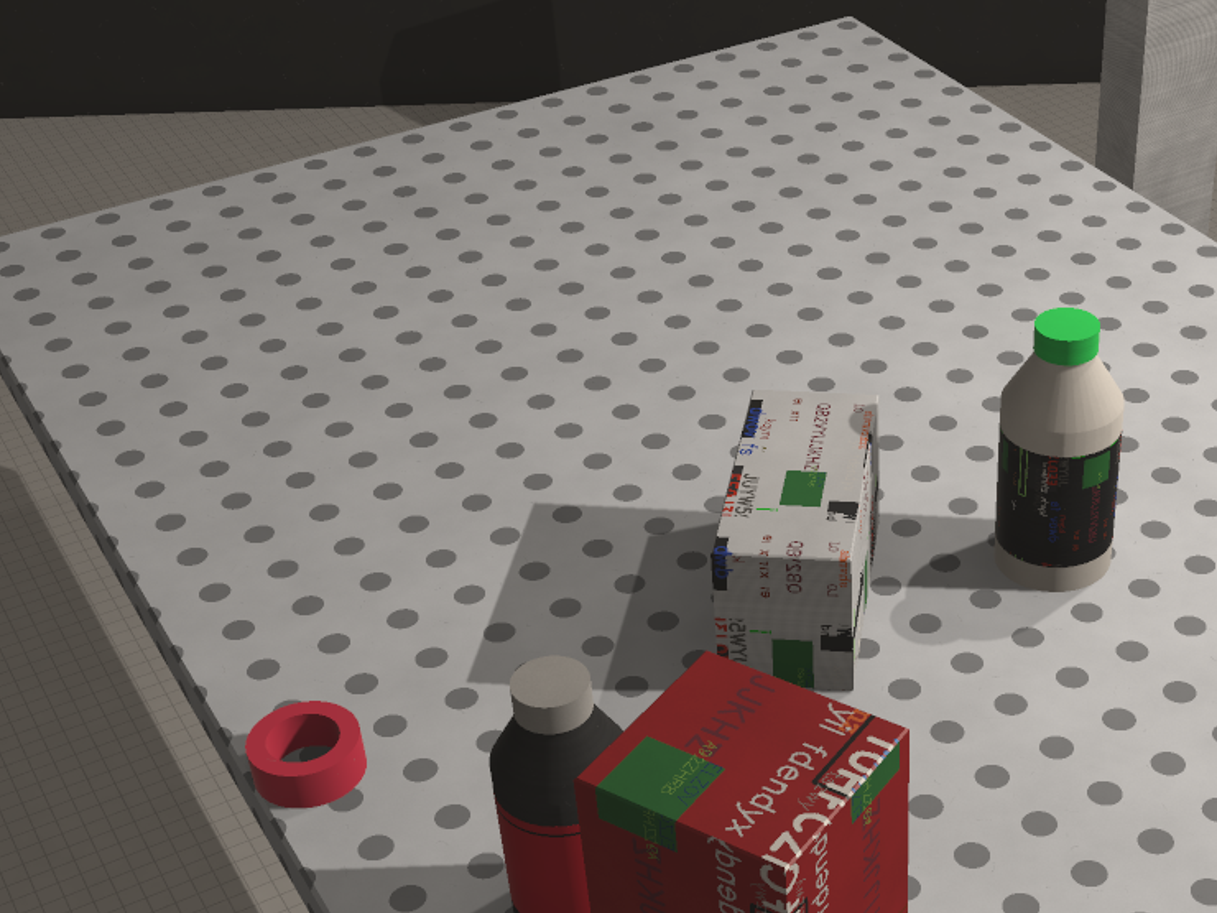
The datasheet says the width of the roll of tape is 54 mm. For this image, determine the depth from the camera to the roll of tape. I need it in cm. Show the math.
Physical span ≈ 5.4 cm (from the question)
Edge pixels: (250, 768), (362, 741)
Span in the image = √((362 - 250)² + (768 - 741)²) = 115 px
Focal length ≈ 2050 px
Distance = focal length · physical span / span in the image = 2050 · 5.4 / 115 = 96.3 cm
